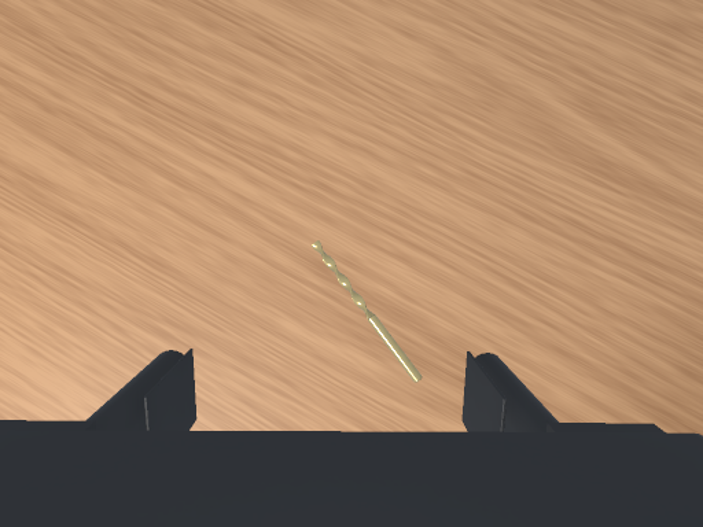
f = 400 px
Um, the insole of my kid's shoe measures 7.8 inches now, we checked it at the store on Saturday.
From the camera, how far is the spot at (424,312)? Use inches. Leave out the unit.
5.2

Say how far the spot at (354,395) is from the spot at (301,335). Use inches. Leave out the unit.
1

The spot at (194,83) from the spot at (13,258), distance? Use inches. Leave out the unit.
3.5

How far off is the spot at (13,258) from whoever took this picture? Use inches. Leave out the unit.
5.5

